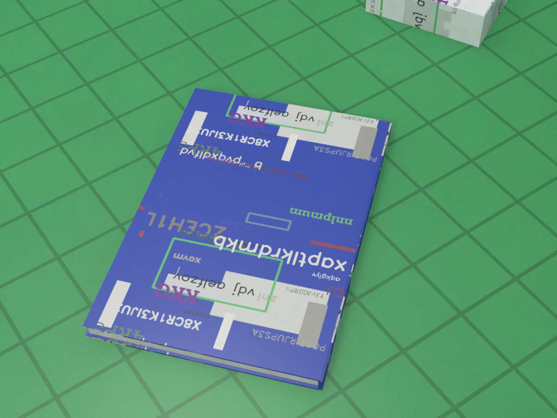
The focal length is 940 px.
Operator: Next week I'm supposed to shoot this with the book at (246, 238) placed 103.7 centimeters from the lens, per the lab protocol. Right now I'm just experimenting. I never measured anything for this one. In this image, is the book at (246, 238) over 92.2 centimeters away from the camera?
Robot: no
